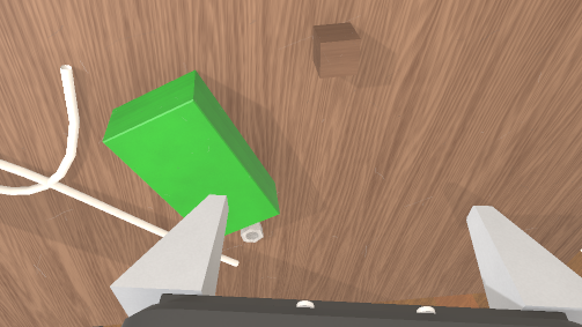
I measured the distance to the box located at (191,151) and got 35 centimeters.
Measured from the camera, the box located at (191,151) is 35 centimeters away.
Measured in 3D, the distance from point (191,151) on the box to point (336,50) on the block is 15 centimeters.
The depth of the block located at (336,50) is 32 centimeters.
